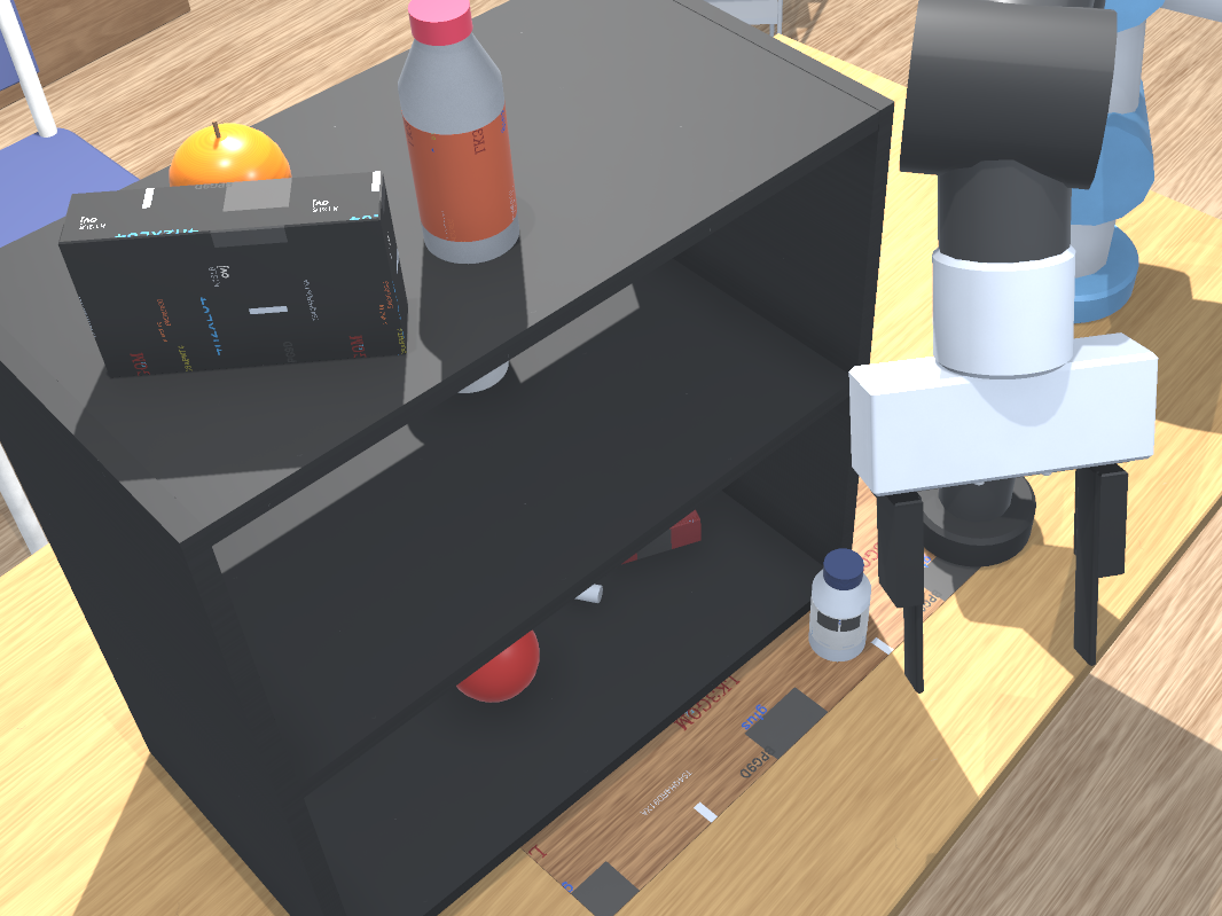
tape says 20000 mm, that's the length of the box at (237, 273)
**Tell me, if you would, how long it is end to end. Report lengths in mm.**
I think there's been a mix-up: it looks like 152 mm, not 20000 mm.

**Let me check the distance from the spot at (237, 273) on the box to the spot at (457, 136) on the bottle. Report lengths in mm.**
129 mm

